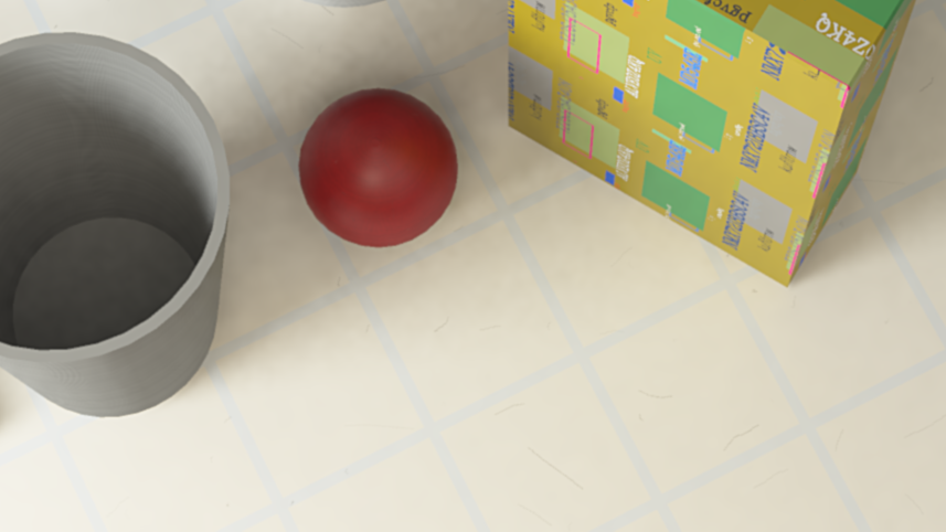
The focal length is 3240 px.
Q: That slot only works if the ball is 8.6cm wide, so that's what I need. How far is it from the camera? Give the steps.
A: True size ≈ 4.2 cm
Endpoints: (322, 112), (433, 223)
Size in the image = sqrt((433 - 322)^2 + (223 - 112)^2) = 157 px
Depth = focal length * true size / size in the image = 3240 * 4.2 / 157 = 86.7 cm
